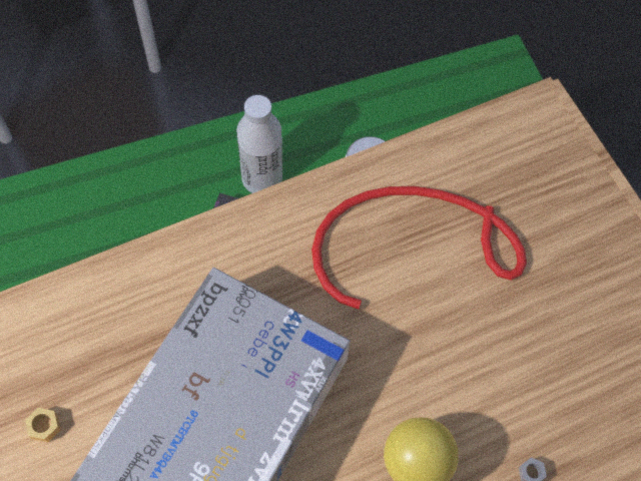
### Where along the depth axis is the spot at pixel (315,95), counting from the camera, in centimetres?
Around 121.3 cm.

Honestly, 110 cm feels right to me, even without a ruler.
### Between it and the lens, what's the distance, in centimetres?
Somewhere near 121.3 cm.

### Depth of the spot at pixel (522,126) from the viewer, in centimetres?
59.9 cm from the camera.

